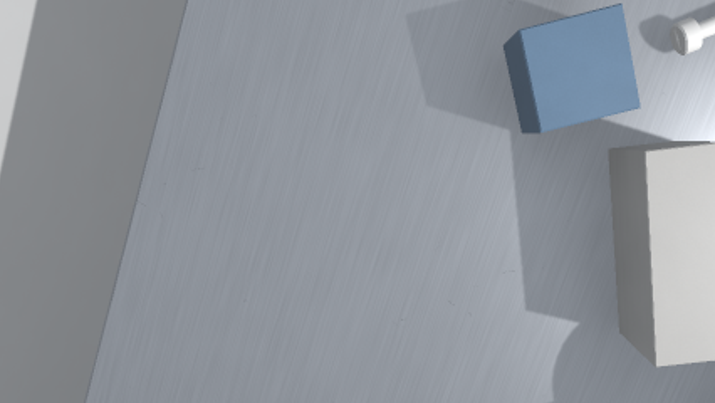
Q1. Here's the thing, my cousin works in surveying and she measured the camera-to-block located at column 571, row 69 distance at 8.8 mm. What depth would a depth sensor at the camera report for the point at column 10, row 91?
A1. 424 mm.

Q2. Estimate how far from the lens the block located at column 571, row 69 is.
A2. That 8.8 mm doesn't fit this picture. I'd estimate 229 mm.

